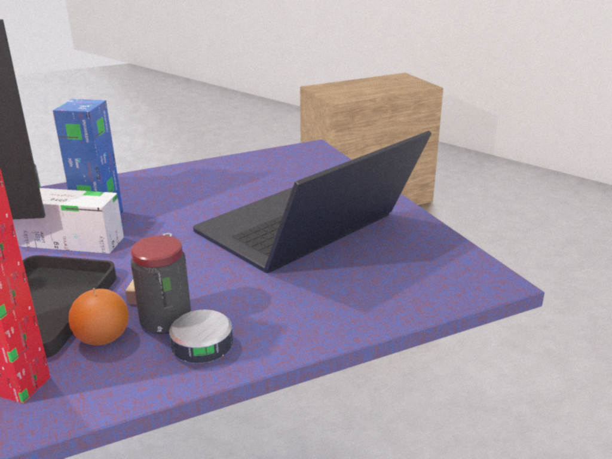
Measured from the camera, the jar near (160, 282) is 35 in away.
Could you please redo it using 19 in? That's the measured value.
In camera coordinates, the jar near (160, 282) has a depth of 19 in.
